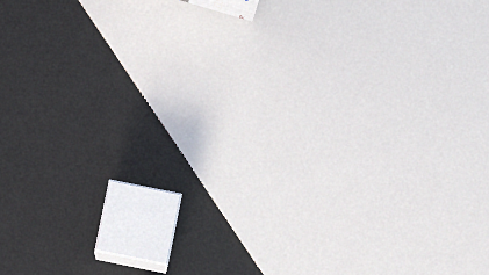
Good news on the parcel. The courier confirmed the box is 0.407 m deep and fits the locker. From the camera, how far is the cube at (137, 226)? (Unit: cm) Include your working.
True span: about 2.8 cm
Endpoints: (102, 219), (173, 233)
Span in pixels = sqrt((173 - 102)^2 + (233 - 219)^2) = 72 px
Focal length: about 1270 px
Distance = focal length * true span / span in pixels = 1270 * 2.8 / 72 = 49.4 cm
